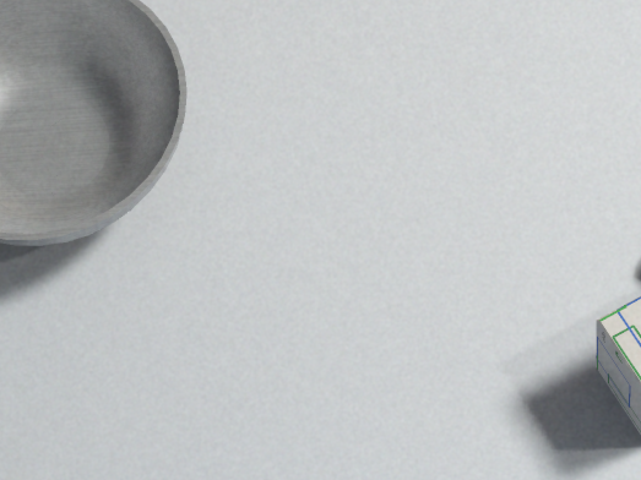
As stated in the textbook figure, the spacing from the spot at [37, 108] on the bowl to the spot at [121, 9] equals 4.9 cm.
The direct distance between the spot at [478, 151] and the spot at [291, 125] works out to 6.7 cm.
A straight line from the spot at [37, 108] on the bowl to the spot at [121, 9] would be 4.9 cm long.
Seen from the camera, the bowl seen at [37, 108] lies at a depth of 96.2 cm.
